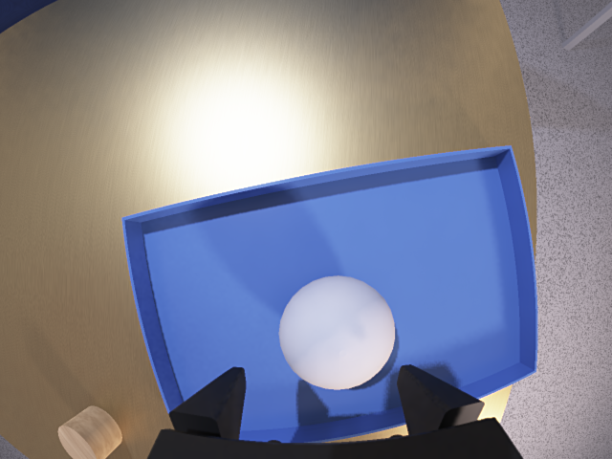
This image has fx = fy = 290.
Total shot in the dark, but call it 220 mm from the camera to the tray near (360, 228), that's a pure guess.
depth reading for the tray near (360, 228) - 196 mm
